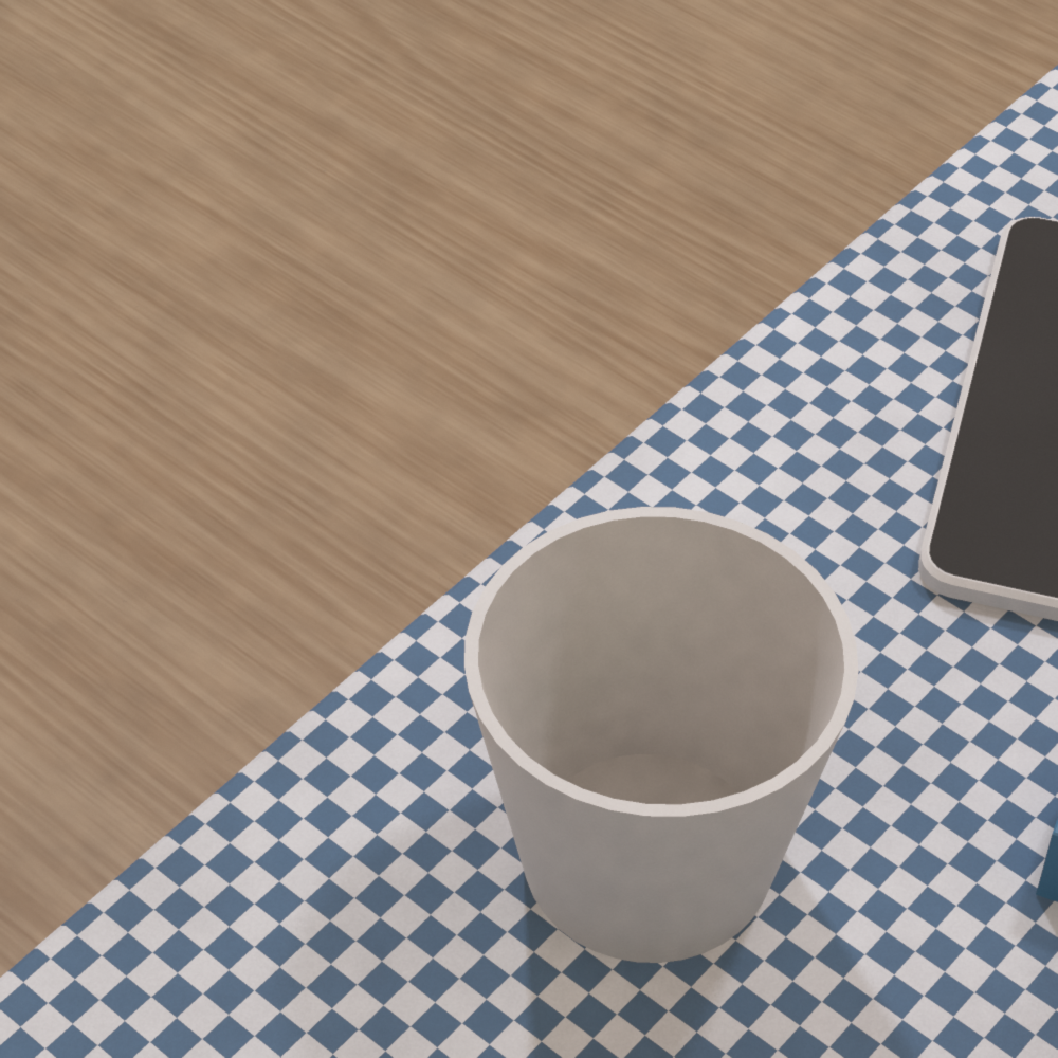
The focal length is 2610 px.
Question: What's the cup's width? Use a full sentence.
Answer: For the cup, the width is 8.2 centimeters.

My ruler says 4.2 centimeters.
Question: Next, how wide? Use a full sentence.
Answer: The physical width of the cup comes out to 4.2 centimeters.

